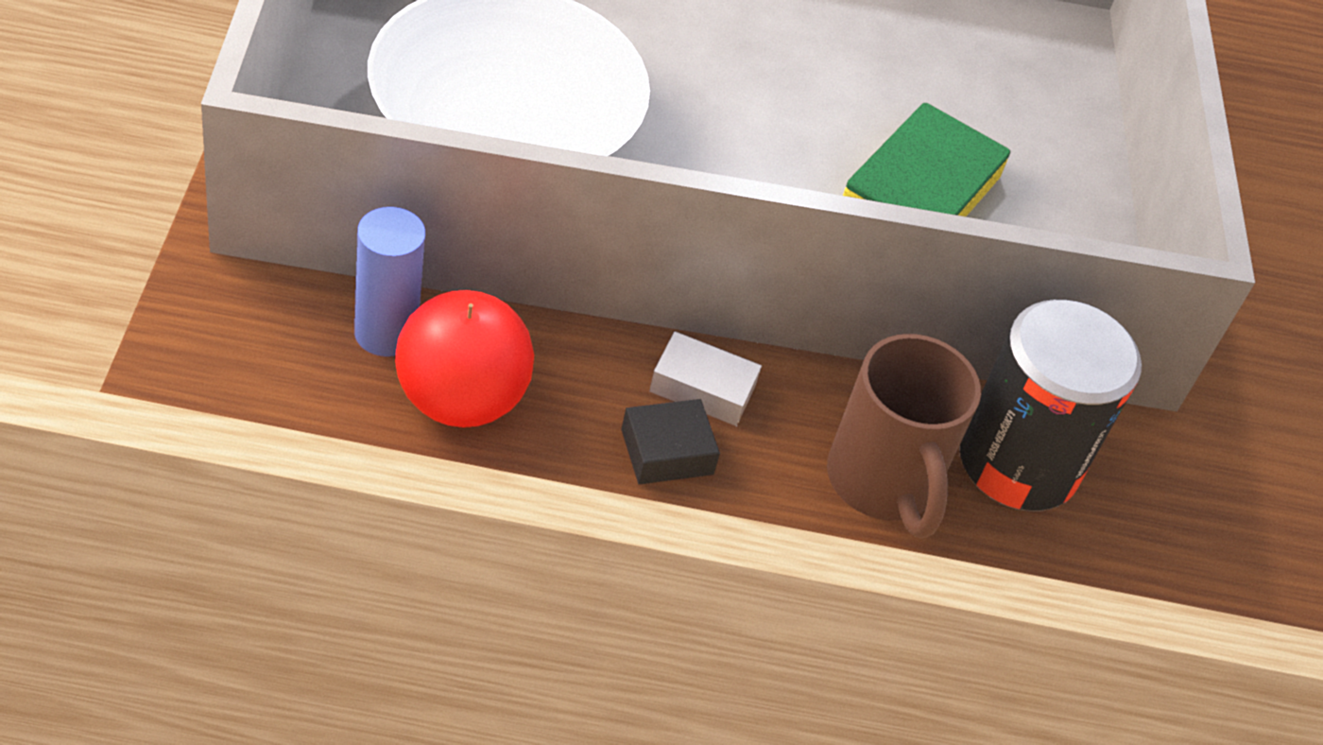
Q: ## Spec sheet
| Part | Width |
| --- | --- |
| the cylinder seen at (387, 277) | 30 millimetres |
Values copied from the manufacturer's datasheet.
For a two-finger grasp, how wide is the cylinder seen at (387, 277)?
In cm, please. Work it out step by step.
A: Real size ≈ 3.0 cm (your figure)
No estimate is needed, so the answer is 3.0 cm.
